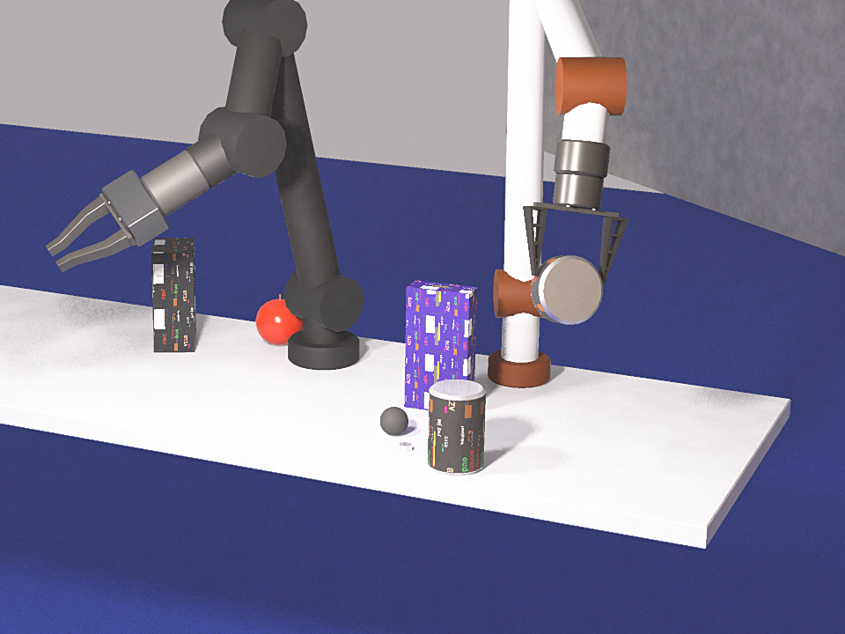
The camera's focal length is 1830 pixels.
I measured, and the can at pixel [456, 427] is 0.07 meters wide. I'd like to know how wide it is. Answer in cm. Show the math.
Actual span ≈ 7.0 cm, as given
There's nothing to calculate: the width is 7.0 cm.
